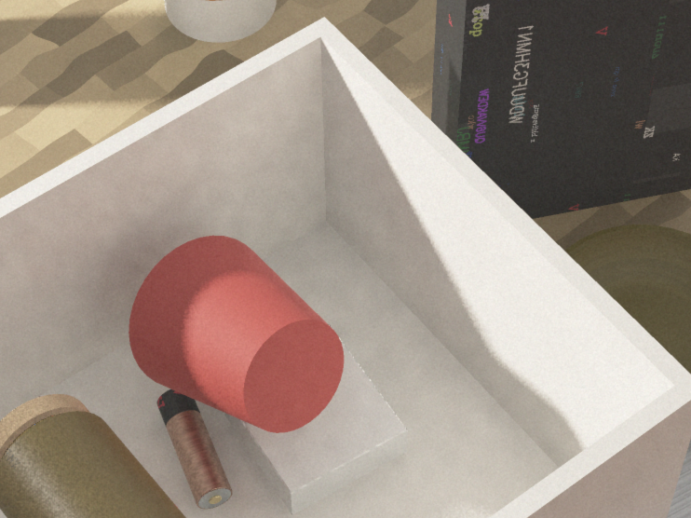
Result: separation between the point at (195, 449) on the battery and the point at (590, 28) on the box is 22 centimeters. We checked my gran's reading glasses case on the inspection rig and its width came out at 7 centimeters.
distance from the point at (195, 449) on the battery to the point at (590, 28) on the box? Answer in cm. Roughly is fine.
22 centimeters
